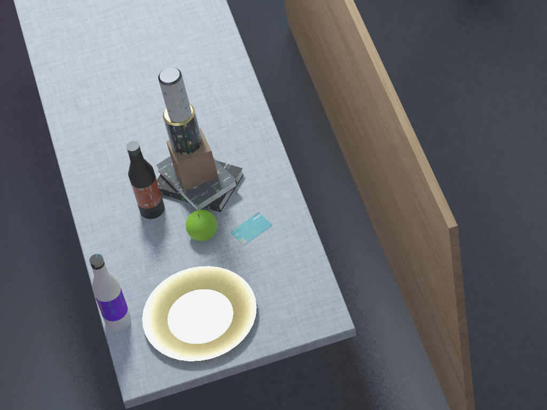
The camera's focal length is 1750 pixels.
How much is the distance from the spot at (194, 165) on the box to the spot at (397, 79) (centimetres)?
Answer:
about 135 cm
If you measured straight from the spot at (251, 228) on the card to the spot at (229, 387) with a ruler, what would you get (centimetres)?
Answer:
about 72 cm
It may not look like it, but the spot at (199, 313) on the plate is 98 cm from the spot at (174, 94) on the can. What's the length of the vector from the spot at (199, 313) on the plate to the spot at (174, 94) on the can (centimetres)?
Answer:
98 cm
